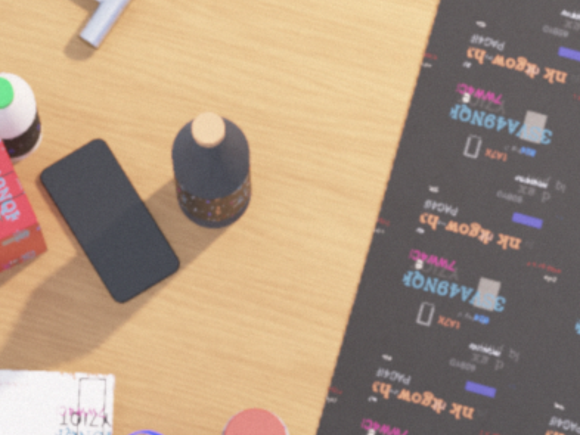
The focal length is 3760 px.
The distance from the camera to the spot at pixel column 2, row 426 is 3.73 m.
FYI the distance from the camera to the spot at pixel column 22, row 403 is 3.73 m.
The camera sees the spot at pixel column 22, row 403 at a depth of 3.73 m.
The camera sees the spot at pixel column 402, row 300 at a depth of 4.39 m.
